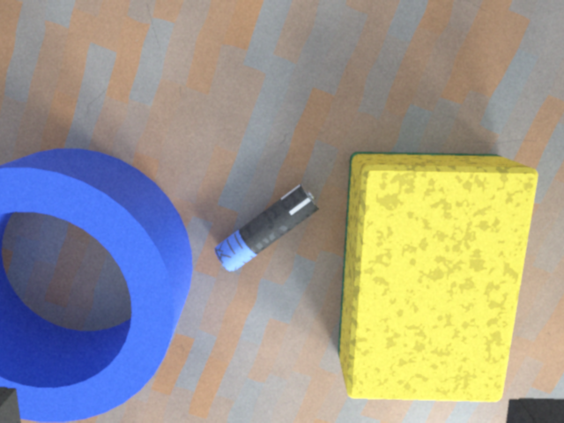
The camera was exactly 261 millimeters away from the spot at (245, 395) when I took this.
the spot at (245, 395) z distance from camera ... 261 millimeters
